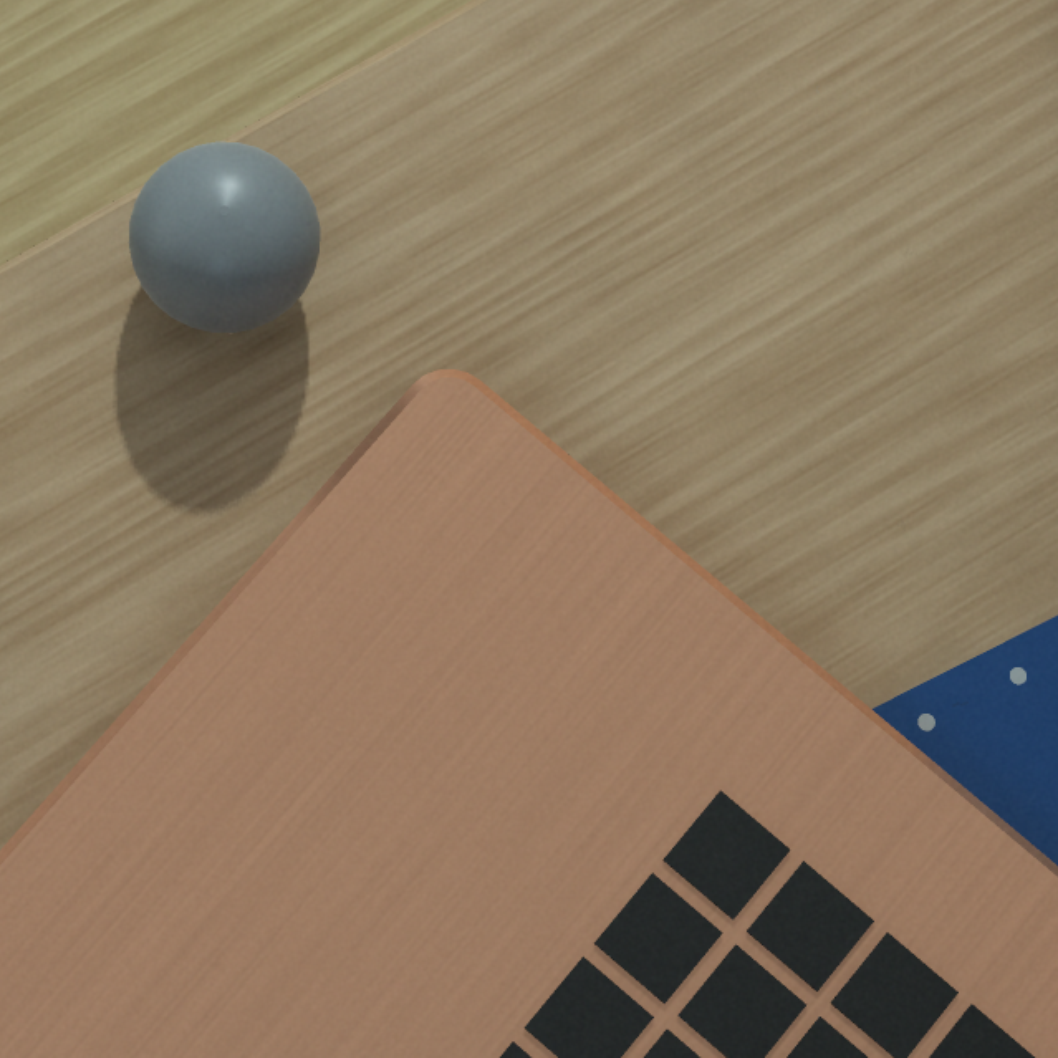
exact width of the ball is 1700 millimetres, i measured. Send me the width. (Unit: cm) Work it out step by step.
1700 millimetres can't be right, so I'll go by the picture.
Distance: about 56.8 cm
Edge pixels: (129, 237), (318, 237)
Apparent span = 318 - 129 = 189 px
Focal length: about 3200 px
Physical span = distance * apparent span / focal length = 56.8 * 189 / 3200 = 3.4 cm
